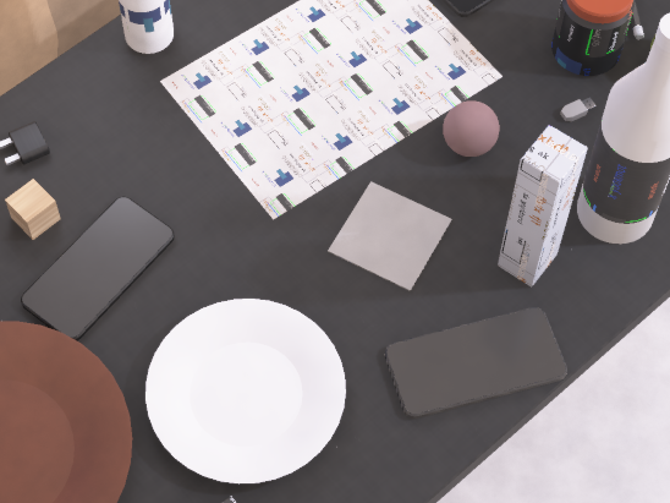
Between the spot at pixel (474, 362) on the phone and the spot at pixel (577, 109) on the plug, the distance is 0.31 meters.
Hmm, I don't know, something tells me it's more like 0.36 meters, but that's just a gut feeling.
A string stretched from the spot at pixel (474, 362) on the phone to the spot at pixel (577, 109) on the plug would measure 0.31 meters.
